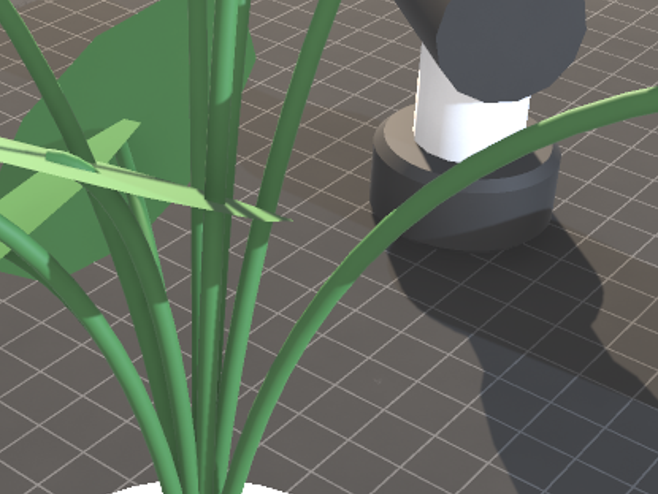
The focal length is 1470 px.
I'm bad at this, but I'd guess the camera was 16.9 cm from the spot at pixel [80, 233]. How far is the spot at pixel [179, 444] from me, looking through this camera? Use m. 0.292
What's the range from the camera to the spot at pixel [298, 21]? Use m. 0.784
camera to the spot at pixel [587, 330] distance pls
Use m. 0.562
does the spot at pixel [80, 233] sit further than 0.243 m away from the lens yes
